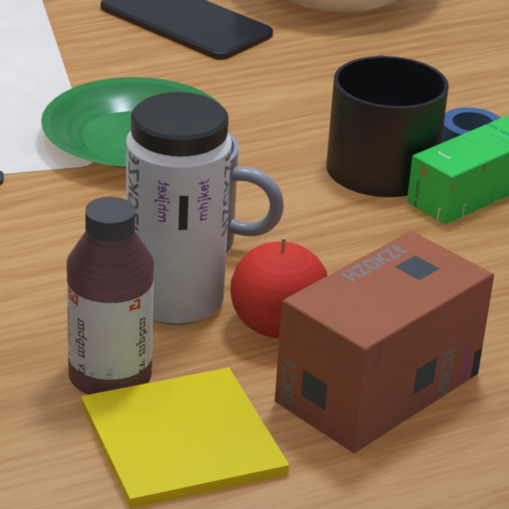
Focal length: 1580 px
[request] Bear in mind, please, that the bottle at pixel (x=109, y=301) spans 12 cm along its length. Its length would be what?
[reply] 12 cm
